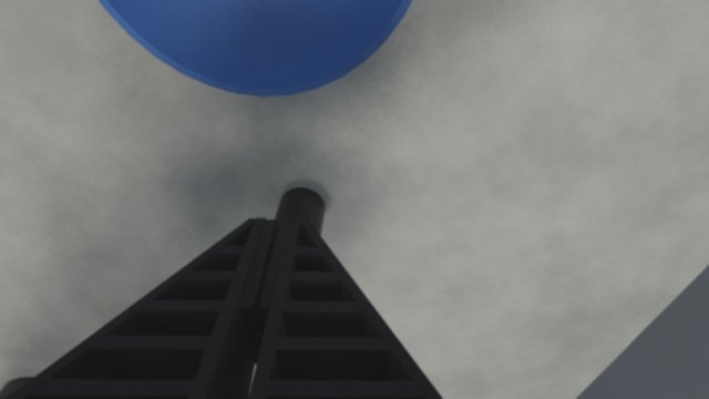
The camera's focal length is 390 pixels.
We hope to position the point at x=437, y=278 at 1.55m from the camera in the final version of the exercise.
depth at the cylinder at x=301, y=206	0.21m
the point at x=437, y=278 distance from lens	0.26m
